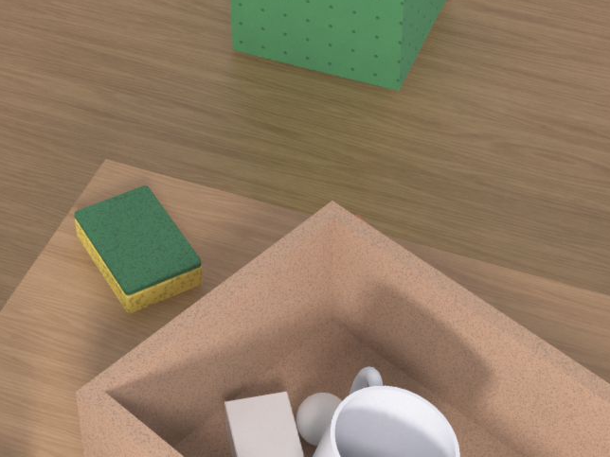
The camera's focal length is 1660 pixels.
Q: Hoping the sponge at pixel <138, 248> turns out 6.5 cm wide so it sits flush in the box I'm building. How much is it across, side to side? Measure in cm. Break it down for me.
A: Distance ≈ 138.0 cm
Endpoints: (100, 272), (174, 224)
Apparent size = √((174 − 100)² + (272 − 224)²) = 88 px
Physical size = distance × apparent size / focal length = 138.0 × 88 / 1660 = 7.3 cm
